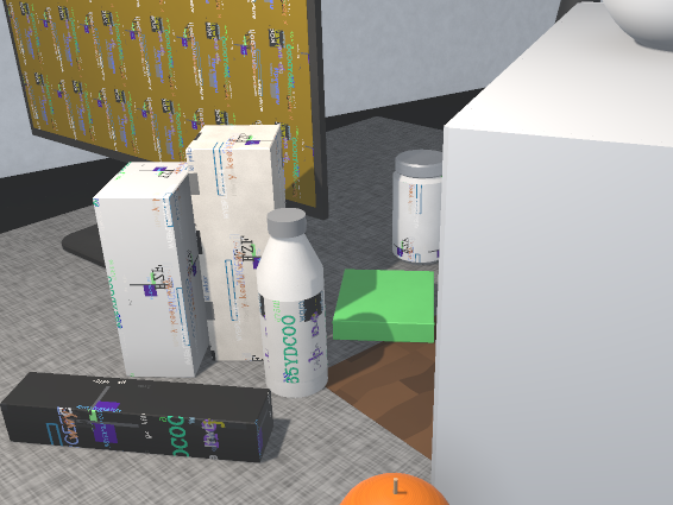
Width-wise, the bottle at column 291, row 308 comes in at 5.1 centimetres.
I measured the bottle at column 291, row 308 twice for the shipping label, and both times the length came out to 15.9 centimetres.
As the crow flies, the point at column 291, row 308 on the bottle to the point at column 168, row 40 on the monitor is 34.4 centimetres.
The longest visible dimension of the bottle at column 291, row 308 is 15.9 centimetres.
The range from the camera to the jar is 79.7 centimetres.
